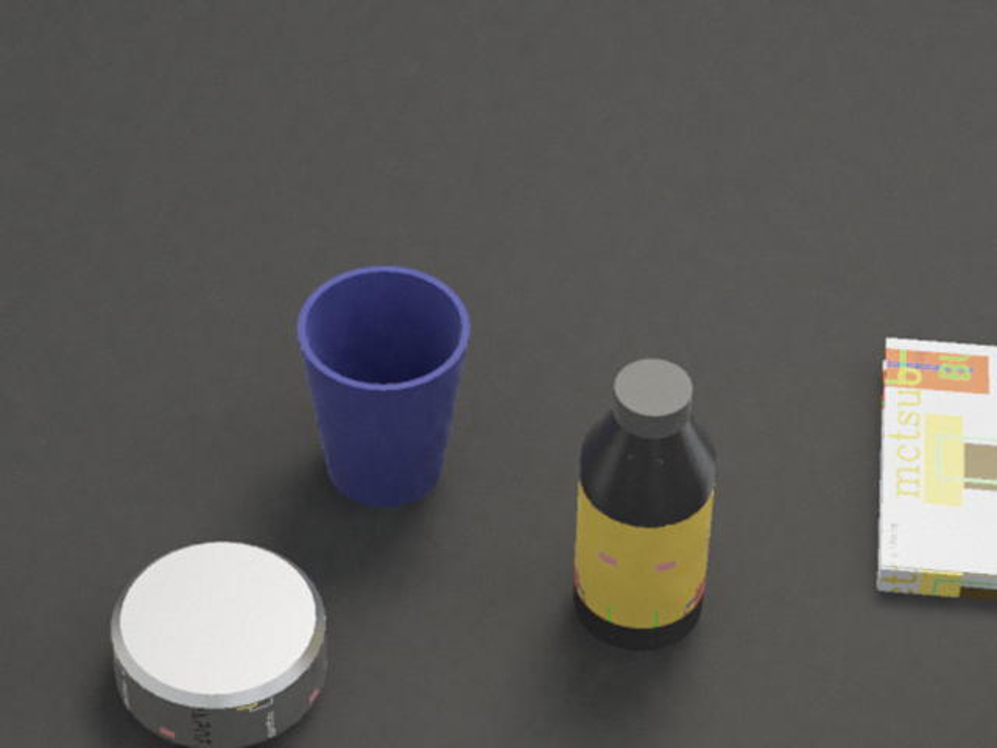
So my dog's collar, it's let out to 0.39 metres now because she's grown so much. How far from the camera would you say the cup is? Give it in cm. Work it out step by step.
True size ≈ 6.3 cm
Edge pixels: (306, 370), (456, 400)
Size in the image = √((456 − 306)² + (400 − 370)²) = 153 px
Focal length ≈ 3470 px
Distance from the camera = focal length × true size / size in the image = 3470 × 6.3 / 153 = 142.9 cm
